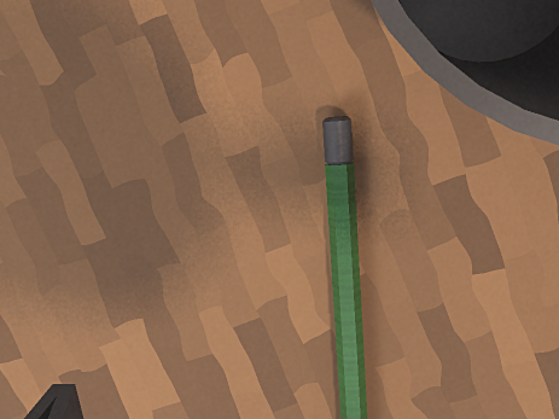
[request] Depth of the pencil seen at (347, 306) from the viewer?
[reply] 201 millimeters
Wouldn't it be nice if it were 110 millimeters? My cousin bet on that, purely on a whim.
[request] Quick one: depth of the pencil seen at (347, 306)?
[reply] 201 millimeters
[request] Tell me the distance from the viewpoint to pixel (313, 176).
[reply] 202 millimeters
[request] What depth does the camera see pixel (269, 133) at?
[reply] 201 millimeters
